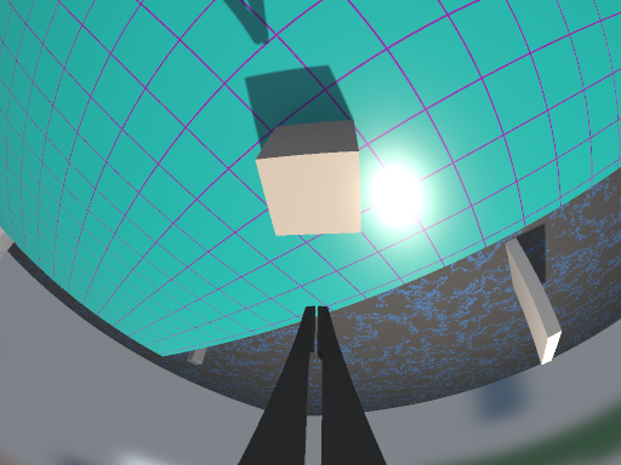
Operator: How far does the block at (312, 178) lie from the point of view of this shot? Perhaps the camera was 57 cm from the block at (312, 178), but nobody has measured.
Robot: 14.9 cm.
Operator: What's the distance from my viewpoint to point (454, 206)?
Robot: 21.7 cm.
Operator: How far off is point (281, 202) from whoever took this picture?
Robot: 16.3 cm.
